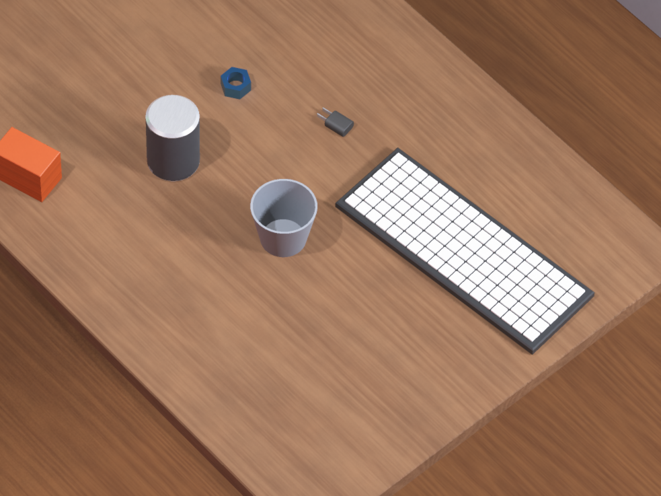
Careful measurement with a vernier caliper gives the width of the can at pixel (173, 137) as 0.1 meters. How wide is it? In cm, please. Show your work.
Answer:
Physical size ≈ 10.0 cm (from the question)
So the width is 10.0 cm.
